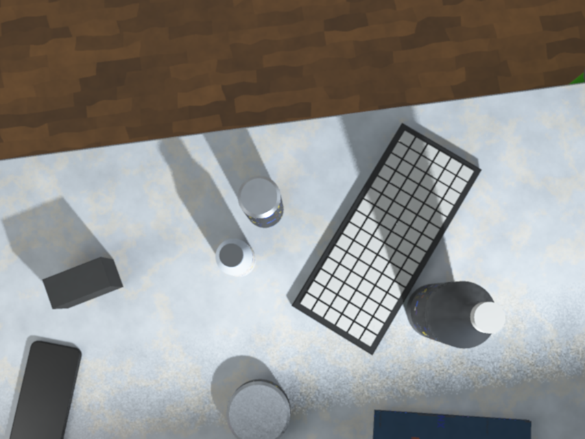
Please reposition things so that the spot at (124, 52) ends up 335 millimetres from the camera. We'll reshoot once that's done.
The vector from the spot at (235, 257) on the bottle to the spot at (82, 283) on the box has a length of 211 millimetres.
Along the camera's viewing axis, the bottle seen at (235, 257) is 888 millimetres out.
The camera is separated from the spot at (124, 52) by 1966 millimetres.
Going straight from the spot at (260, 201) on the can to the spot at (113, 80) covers 1235 millimetres.
